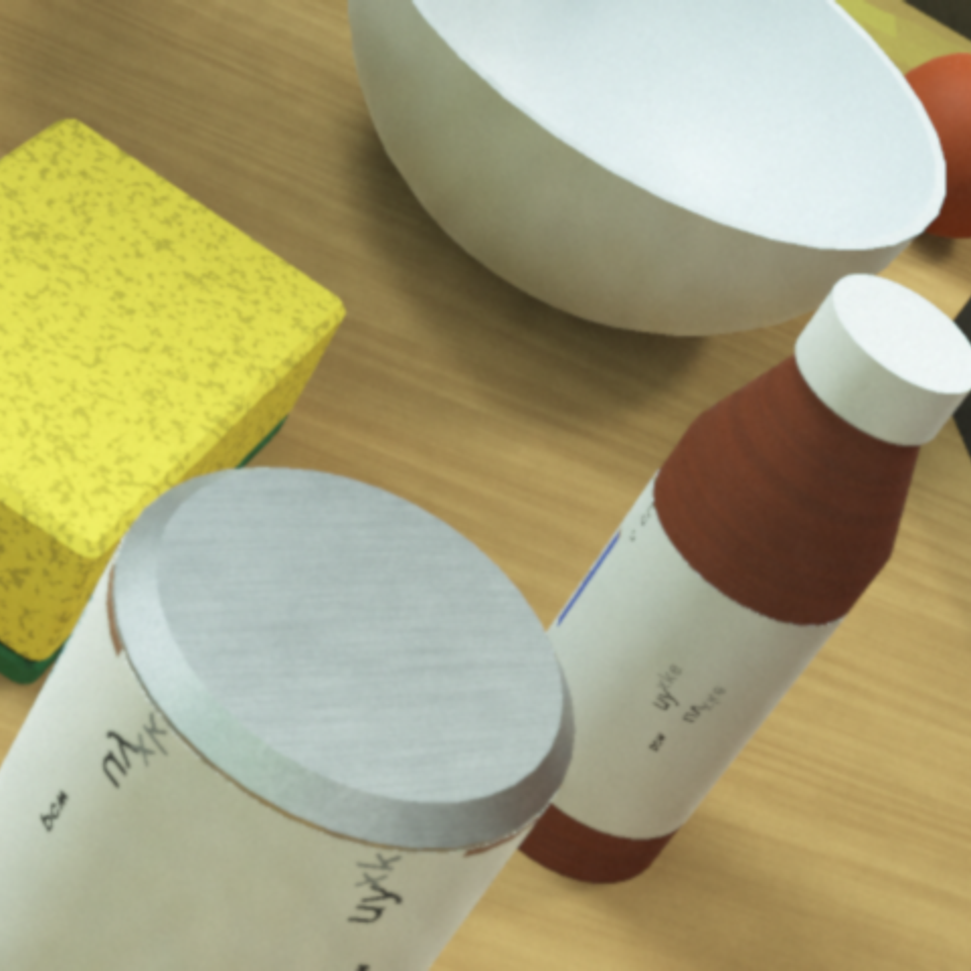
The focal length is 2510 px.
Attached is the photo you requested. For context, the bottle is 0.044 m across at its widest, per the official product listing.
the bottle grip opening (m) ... 0.044
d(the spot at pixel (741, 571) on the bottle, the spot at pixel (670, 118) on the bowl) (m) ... 0.294
